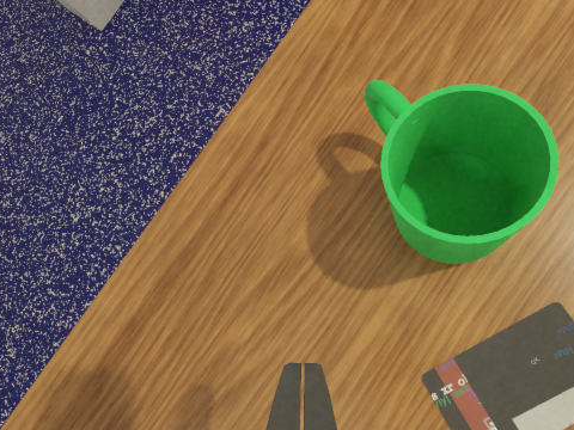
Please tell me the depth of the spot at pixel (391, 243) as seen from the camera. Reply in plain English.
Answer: The distance from the camera to the spot at pixel (391, 243) is 9.9 inches.
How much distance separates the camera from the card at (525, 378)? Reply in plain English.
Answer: The range from the camera to the card at (525, 378) is 8.4 inches.
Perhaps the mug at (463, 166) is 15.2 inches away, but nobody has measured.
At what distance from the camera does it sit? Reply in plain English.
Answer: Relative to the camera, the mug at (463, 166) sits at a depth of 9.6 inches.
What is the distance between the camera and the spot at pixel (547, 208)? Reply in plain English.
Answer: Measured from the camera, the spot at pixel (547, 208) is 8.9 inches away.
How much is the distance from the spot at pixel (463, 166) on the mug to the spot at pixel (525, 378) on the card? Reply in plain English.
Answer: The straight-line distance between the spot at pixel (463, 166) on the mug and the spot at pixel (525, 378) on the card is 4.8 inches.
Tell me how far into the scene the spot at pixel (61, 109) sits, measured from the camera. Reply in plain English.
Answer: The range from the camera to the spot at pixel (61, 109) is 65.5 inches.
